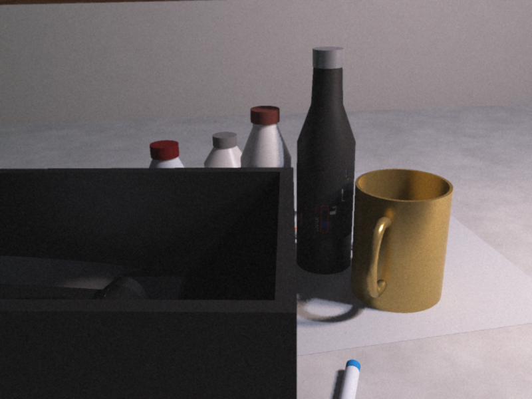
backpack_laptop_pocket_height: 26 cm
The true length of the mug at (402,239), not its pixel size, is 14 cm.
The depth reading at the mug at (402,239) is 51 cm.
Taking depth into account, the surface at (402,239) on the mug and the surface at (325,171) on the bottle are 10 cm apart.
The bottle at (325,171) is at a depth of 56 cm.
